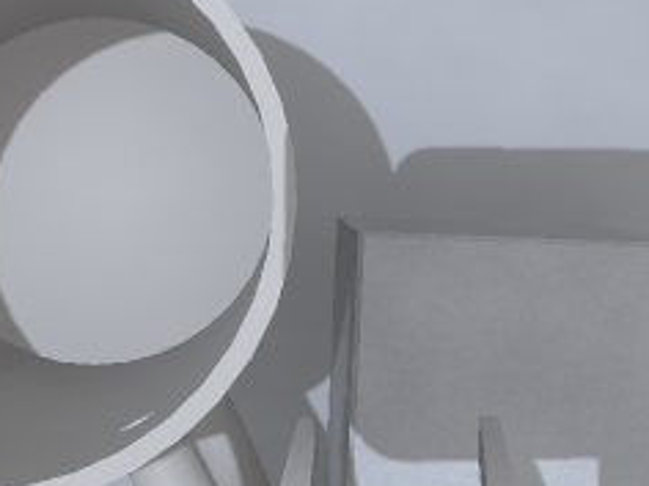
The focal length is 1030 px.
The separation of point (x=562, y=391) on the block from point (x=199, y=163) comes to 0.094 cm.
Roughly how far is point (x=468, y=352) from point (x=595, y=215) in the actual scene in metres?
0.077 meters.
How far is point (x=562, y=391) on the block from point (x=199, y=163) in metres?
About 0.094 meters, going by the photo. Is 0.094 cm a typo?
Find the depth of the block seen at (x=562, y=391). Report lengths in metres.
0.17 meters.
